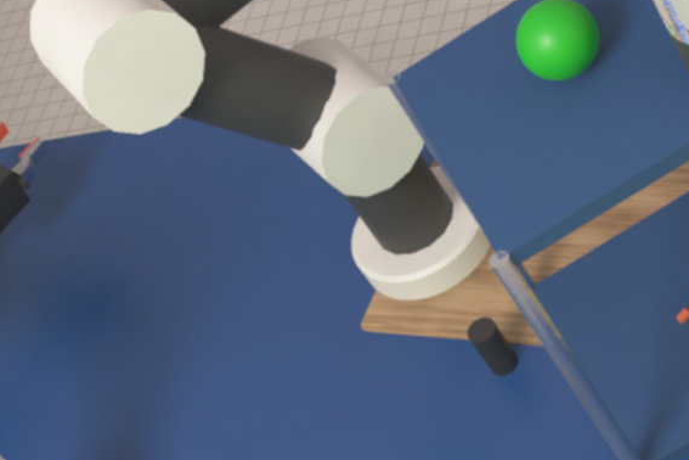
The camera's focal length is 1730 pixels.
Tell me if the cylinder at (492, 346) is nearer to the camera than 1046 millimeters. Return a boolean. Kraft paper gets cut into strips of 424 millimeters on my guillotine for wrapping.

false

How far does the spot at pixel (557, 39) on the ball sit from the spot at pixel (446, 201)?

388 millimeters

